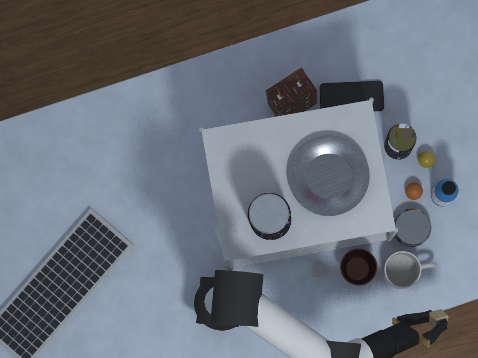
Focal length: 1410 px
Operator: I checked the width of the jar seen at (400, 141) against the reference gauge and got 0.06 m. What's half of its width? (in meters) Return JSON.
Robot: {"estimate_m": 0.03}
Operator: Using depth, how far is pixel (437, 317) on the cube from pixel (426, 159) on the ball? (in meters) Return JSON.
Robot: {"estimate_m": 0.4}
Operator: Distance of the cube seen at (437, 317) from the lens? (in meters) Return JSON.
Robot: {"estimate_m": 2.85}
